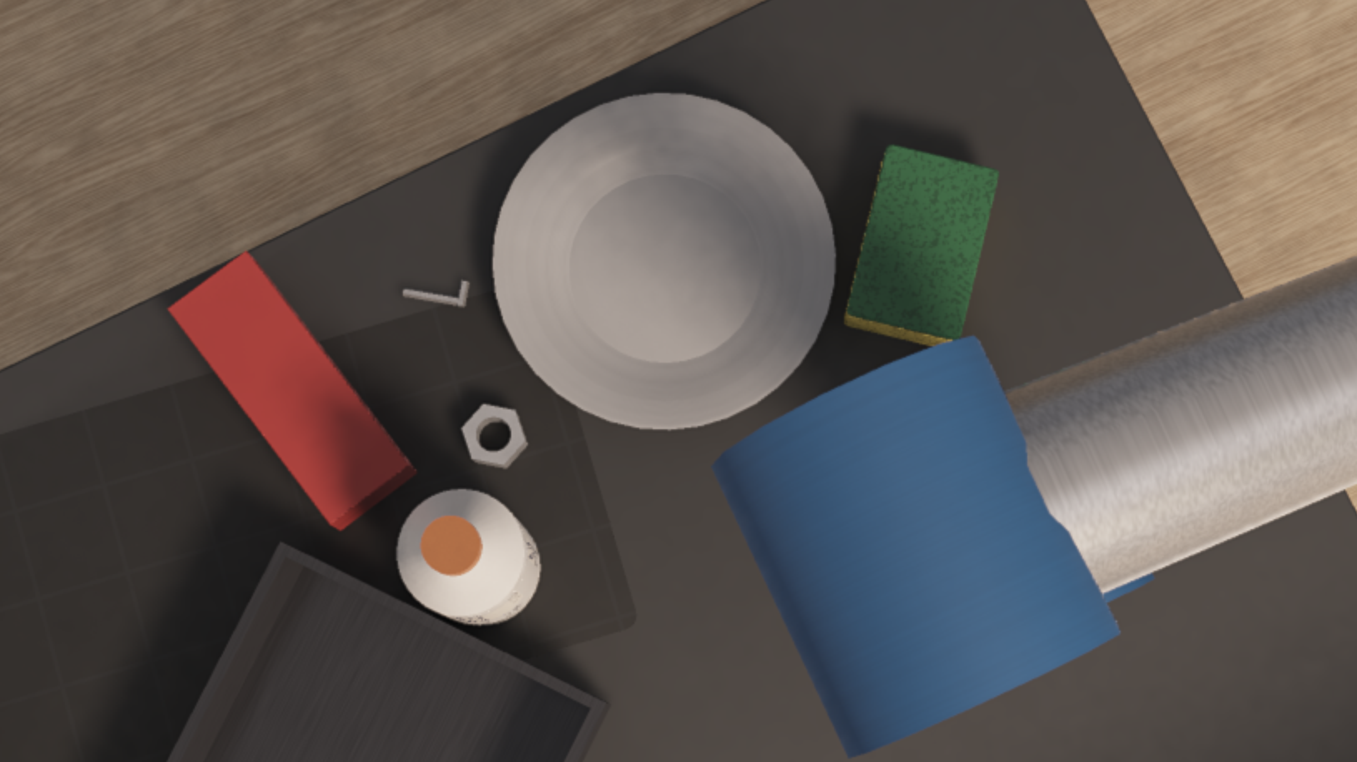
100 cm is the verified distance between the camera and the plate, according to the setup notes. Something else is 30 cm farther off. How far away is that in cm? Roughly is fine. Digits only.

130

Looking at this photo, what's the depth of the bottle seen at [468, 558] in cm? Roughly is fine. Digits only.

87

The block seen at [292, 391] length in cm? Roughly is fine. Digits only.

13

